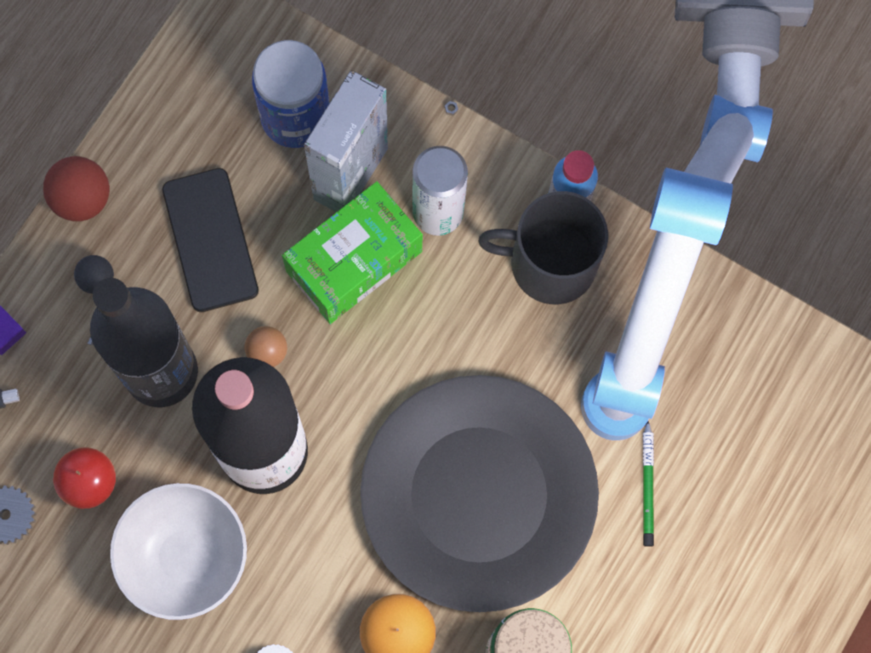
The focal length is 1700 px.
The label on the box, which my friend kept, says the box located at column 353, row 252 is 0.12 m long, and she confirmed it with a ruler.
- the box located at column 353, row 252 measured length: 0.12 m
